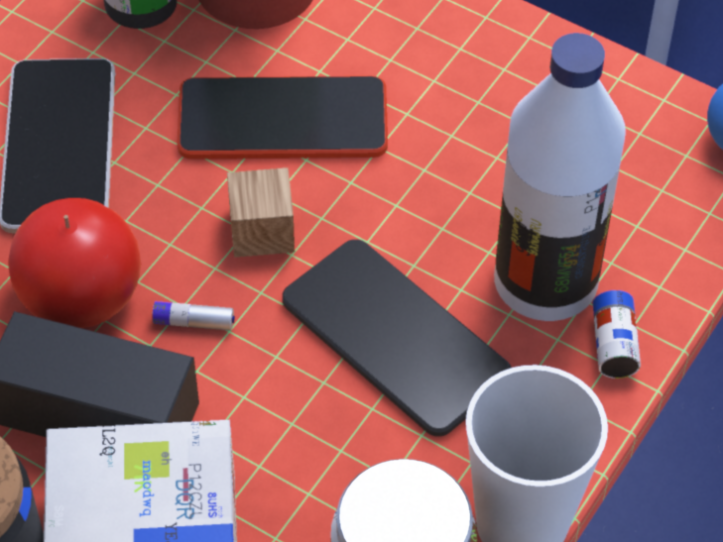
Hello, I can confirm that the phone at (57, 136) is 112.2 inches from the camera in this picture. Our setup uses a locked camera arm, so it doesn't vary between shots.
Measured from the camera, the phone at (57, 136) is 112.2 inches away.
